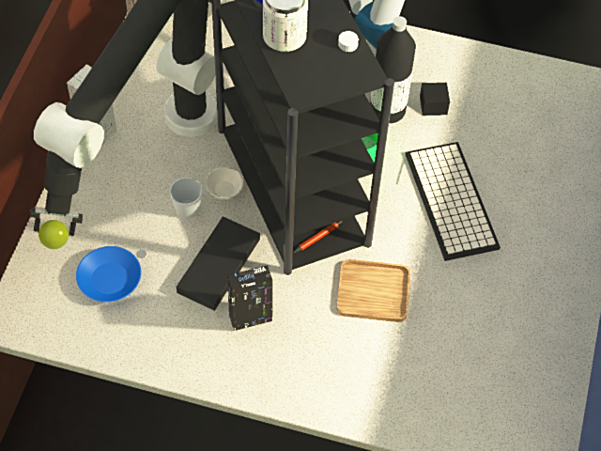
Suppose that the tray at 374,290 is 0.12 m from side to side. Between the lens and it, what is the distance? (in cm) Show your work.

Real size ≈ 12.0 cm, as given
Edge pixels: (339, 287), (408, 294)
Apparent size = √((408 − 339)² + (294 − 287)²) = 69 px
Focal length ≈ 1230 px
Depth = focal length × real size ÷ apparent size = 1230 × 12.0 ÷ 69 = 213.9 cm
